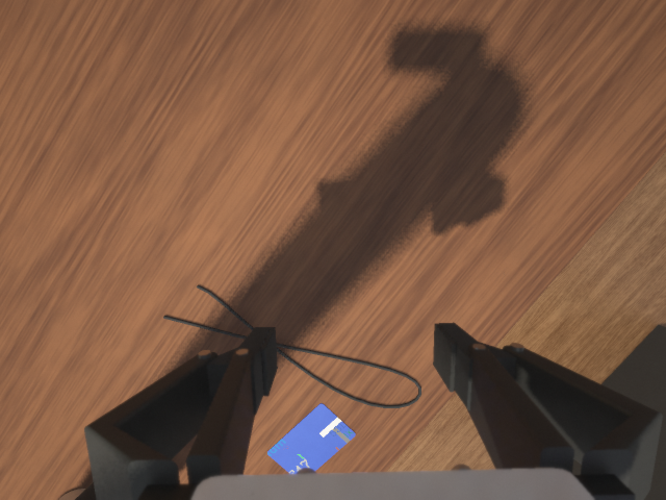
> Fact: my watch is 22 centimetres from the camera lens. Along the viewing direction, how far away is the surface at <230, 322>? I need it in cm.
30.1
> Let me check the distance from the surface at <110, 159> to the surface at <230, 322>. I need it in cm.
18.9
